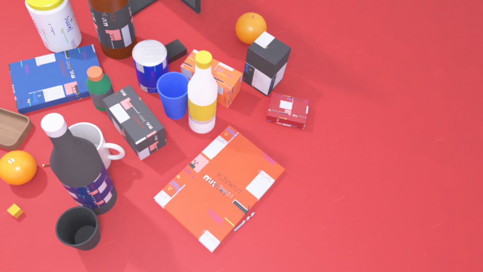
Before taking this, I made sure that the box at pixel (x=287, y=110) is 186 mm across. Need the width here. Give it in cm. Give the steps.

True span = 18.6 cm (from the question)
No estimate is needed, so the answer is 18.6 cm.
